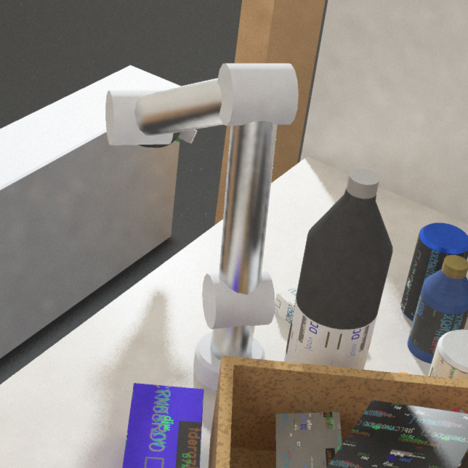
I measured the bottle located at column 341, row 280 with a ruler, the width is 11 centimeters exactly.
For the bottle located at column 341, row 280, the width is 11 centimeters.
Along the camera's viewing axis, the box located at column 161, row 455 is 128.9 centimeters out.
